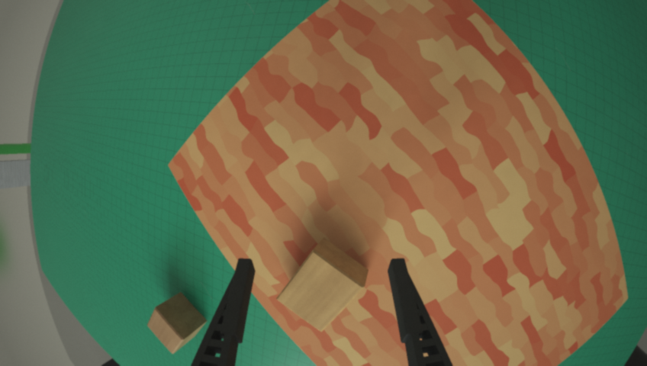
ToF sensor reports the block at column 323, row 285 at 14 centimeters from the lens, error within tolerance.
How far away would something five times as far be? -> 70 centimeters.
